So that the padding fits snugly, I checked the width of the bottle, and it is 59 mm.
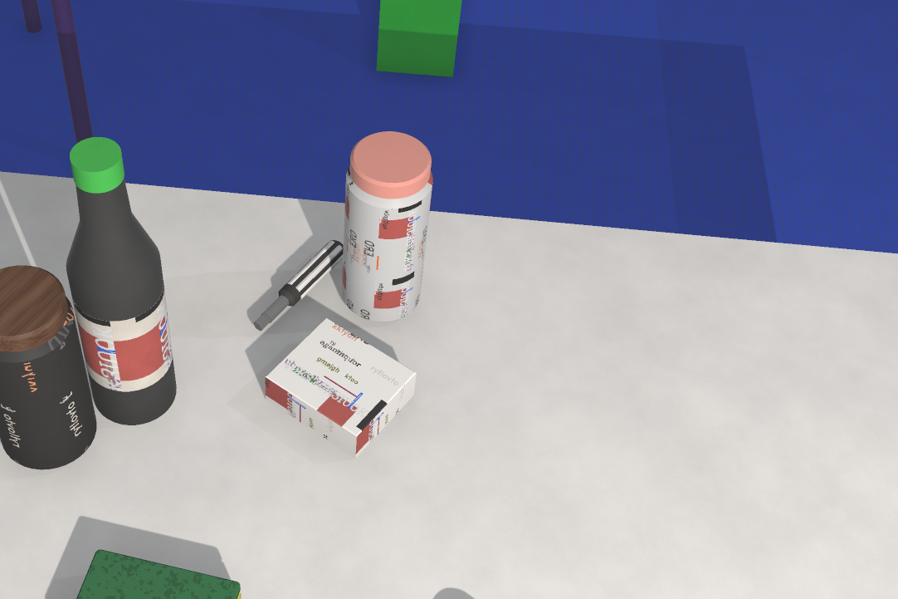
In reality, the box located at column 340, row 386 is 87 mm wide.
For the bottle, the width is 59 mm.
